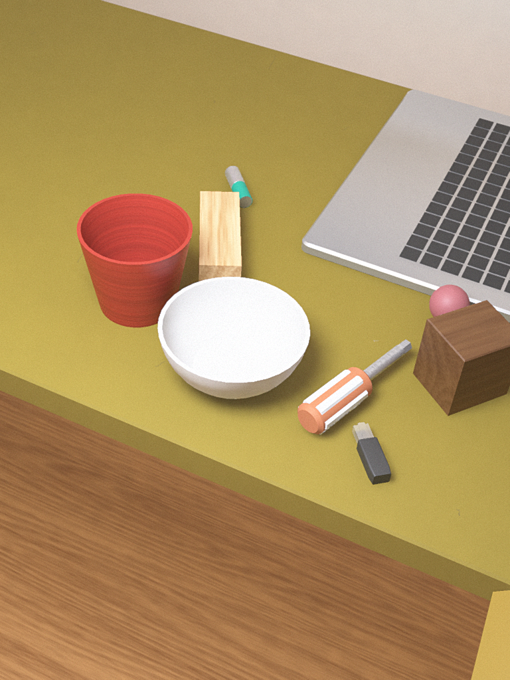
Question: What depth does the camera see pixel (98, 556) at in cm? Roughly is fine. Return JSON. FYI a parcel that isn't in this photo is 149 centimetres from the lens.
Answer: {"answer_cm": 147}

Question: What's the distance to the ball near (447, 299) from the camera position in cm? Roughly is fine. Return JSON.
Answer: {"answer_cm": 77}

